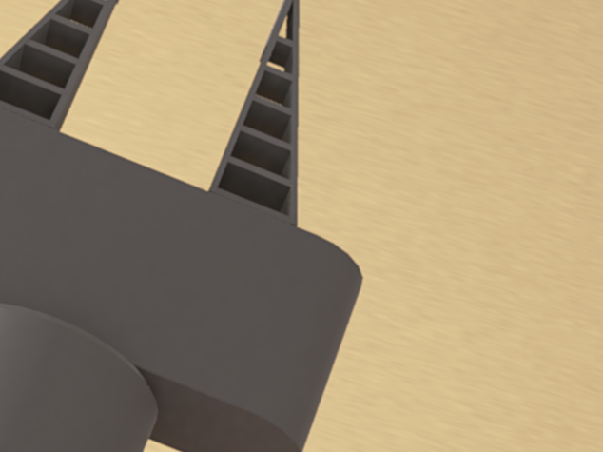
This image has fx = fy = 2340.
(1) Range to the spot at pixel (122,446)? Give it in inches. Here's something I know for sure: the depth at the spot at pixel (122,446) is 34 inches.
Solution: 34 inches
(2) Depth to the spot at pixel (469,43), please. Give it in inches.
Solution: 99.3 inches
